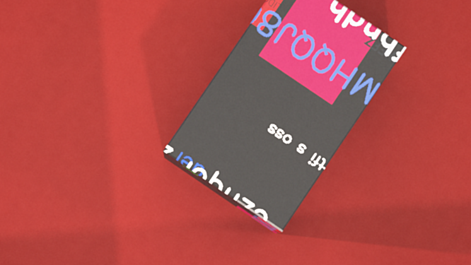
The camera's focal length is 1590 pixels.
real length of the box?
Around 121 mm.
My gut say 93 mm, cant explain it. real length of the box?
Around 121 mm.
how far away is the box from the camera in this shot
Around 842 mm.
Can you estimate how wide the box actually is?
Around 75 mm.
